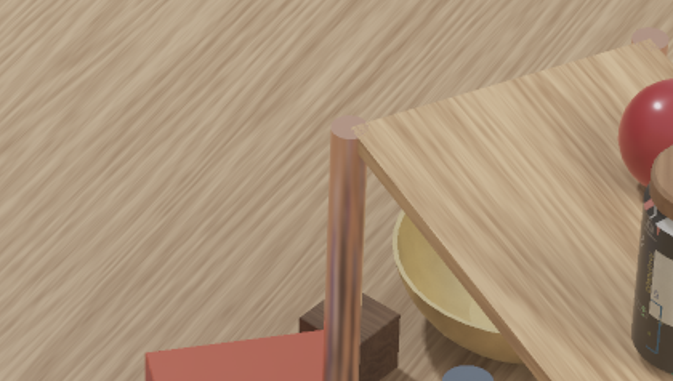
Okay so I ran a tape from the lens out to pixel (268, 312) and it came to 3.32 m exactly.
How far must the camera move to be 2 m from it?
1.32 m
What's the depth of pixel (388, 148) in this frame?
2.89 m
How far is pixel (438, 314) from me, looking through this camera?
3.22 m
